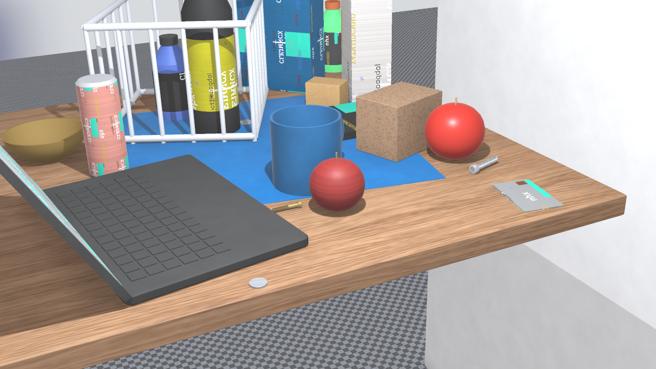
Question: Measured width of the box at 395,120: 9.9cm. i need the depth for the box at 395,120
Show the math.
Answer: Physical span: about 9.9 cm, as given
Edge pixels: (356, 111), (424, 127)
Apparent span = sqrt((424 - 356)^2 + (127 - 111)^2) = 70 px
Focal length: about 750 px
Depth = focal length * physical span / apparent span = 750 * 9.9 / 70 = 106.1 cm
